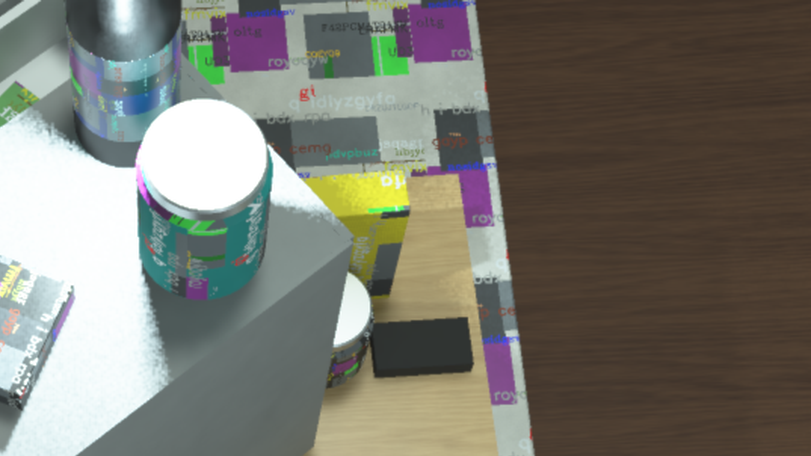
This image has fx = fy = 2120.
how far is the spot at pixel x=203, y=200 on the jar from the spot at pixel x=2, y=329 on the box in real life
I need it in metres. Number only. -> 0.18
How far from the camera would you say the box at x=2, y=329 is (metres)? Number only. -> 1.44
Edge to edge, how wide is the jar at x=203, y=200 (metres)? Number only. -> 0.08
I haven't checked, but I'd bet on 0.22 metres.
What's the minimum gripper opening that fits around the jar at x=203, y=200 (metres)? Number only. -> 0.08
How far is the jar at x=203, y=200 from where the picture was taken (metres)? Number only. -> 1.35
